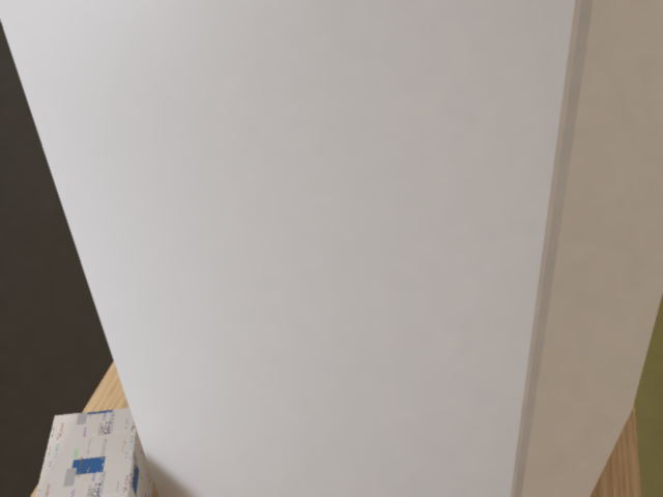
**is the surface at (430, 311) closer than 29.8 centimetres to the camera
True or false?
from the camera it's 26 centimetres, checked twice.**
true

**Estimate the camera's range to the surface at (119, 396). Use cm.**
57.8 centimetres

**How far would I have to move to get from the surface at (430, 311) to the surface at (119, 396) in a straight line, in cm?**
37.9 centimetres

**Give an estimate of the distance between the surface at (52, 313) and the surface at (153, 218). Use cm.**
69.3 centimetres

